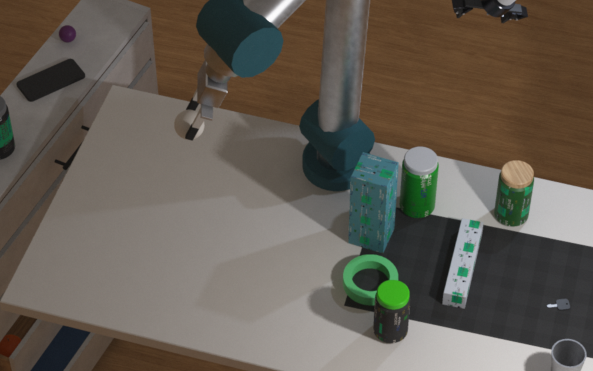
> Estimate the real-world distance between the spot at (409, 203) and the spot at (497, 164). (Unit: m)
roughly 1.14m
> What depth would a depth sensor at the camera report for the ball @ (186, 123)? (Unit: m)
roughly 3.13m
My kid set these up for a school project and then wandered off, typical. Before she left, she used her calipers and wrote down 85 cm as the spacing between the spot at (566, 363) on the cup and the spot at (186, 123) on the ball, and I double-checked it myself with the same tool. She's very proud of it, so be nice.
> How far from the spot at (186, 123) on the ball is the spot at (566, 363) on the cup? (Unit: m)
0.85m
